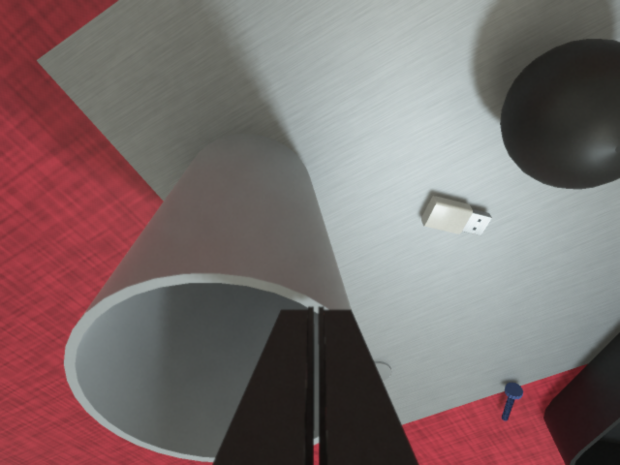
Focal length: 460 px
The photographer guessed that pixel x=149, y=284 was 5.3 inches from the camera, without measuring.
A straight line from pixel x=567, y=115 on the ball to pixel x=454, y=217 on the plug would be 3.3 inches long.
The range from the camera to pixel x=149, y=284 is 4.5 inches.
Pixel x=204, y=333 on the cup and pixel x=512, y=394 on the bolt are 9.2 inches apart.
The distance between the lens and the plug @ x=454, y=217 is 9.2 inches.
